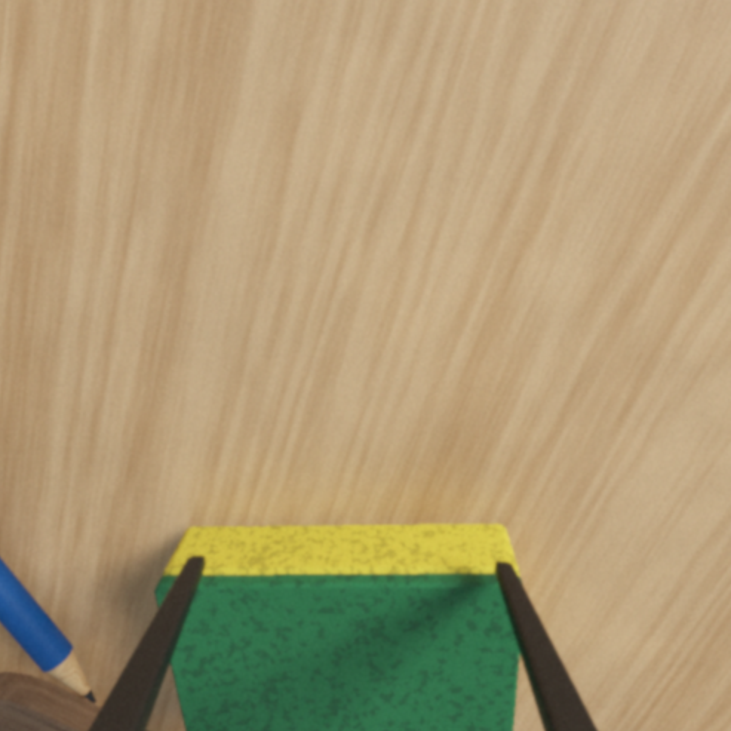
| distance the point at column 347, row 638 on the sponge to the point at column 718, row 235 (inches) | 6 |
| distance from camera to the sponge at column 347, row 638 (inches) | 7 |
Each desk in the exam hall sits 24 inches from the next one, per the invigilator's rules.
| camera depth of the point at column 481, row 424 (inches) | 7 |
